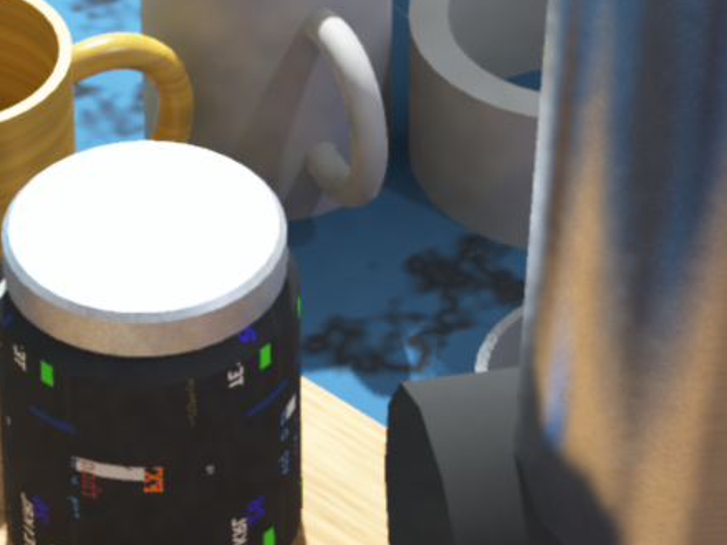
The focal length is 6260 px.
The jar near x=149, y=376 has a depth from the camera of 159 centimeters.
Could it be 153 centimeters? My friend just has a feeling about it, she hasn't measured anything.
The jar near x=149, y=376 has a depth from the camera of 159 centimeters.
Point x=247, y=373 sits 160 centimeters from the camera.
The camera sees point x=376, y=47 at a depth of 176 centimeters.
